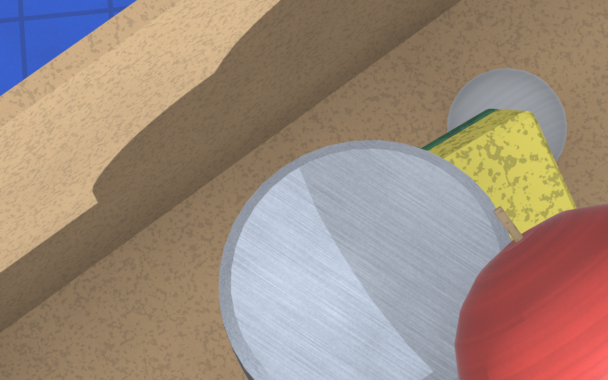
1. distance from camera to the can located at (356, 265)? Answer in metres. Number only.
0.66
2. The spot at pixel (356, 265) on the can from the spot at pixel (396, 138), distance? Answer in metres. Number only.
0.147
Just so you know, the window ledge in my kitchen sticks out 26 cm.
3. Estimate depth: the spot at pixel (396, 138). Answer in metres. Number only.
0.8
